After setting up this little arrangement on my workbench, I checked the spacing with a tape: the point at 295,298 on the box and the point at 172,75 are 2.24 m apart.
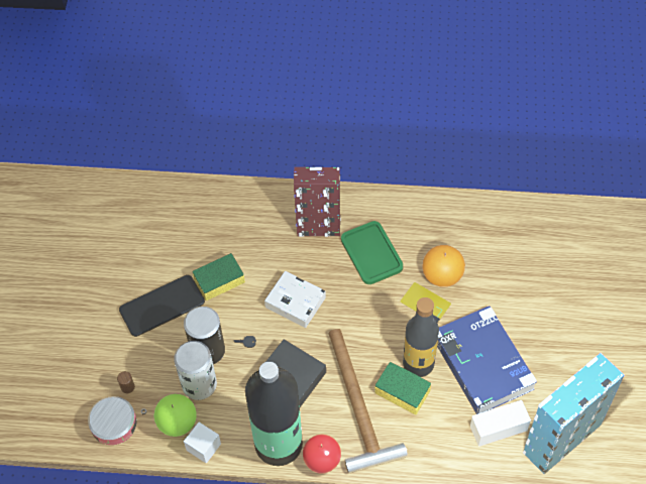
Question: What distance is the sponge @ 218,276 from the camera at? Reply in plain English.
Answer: 3.17 m from the camera.

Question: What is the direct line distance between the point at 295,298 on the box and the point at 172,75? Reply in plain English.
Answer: I'll go with the given 2.24 m.

